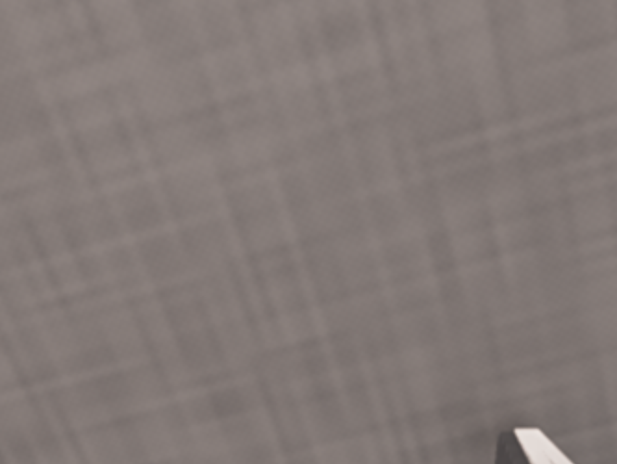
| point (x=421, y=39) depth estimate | 9.9 cm |
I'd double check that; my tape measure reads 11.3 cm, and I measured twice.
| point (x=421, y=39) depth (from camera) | 11.3 cm |
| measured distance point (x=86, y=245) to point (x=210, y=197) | 2 cm |
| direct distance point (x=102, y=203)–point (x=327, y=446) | 5.3 cm |
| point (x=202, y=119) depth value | 11.6 cm |
